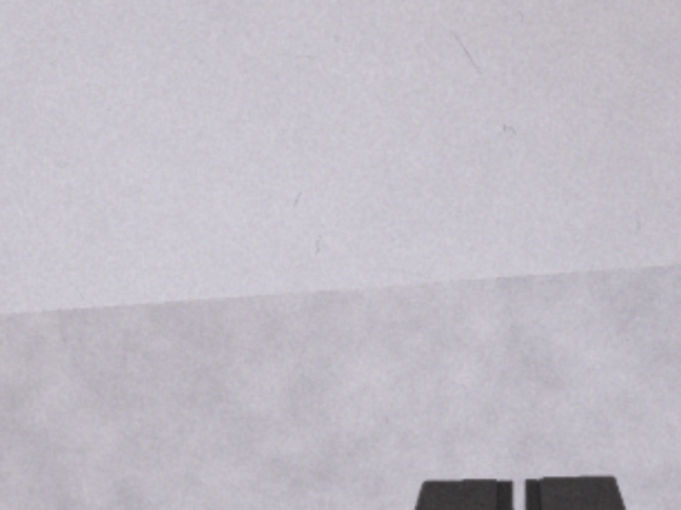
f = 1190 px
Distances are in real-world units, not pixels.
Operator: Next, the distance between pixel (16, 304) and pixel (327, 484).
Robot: 36.9 inches.
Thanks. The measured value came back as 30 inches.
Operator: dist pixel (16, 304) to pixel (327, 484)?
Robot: 30 inches.
